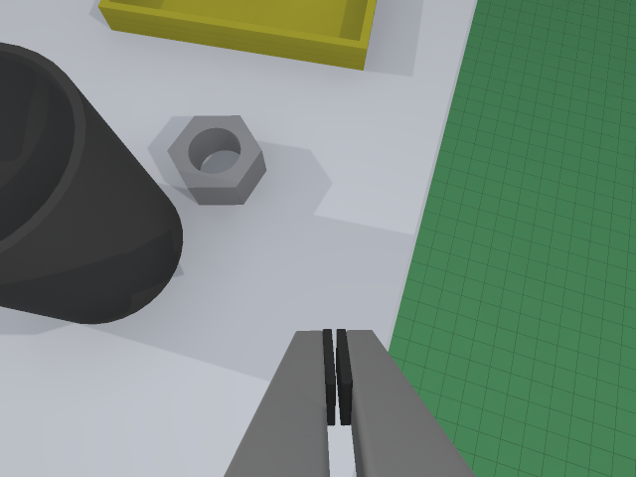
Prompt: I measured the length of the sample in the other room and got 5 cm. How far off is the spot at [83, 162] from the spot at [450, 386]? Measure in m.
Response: around 0.762 m

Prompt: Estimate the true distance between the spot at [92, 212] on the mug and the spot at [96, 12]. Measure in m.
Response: around 0.188 m

